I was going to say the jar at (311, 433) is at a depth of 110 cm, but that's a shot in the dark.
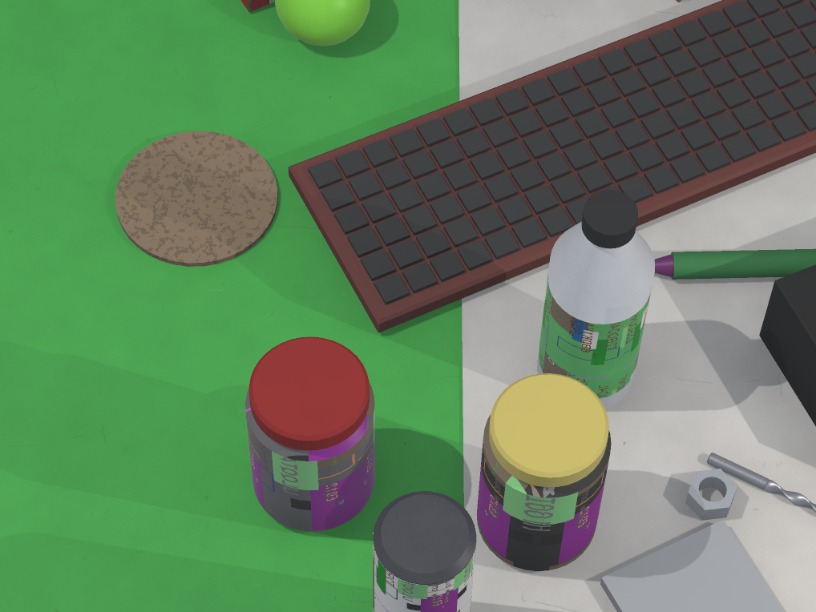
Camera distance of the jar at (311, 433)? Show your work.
Physical span: about 6.9 cm
Edges: (248, 439), (374, 429)
Apparent span = sqrt((374 - 248)^2 + (439 - 429)^2) = 126 px
Focal length: about 2200 px
Depth = focal length * physical span / apparent span = 2200 * 6.9 / 126 = 120.5 cm
